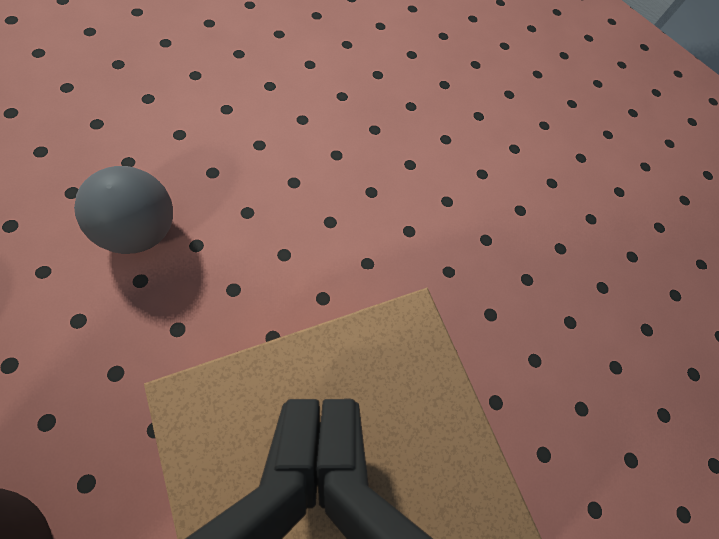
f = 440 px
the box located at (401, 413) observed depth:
5.7 in
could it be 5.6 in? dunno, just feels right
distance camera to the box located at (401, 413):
5.7 in
